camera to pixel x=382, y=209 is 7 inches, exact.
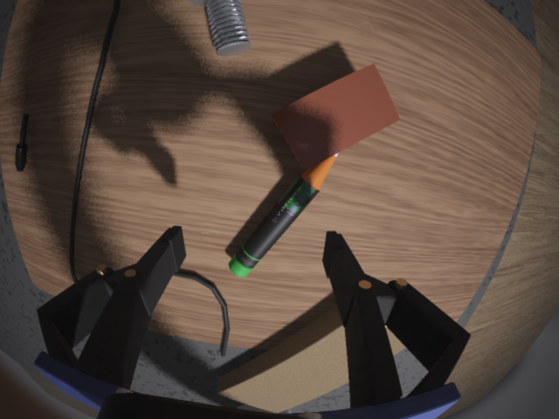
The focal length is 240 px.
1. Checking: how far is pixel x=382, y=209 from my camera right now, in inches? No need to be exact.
7 inches.
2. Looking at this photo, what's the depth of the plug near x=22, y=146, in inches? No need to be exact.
About 5 inches.
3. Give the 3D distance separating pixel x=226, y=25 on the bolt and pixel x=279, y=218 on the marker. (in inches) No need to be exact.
About 5 inches.
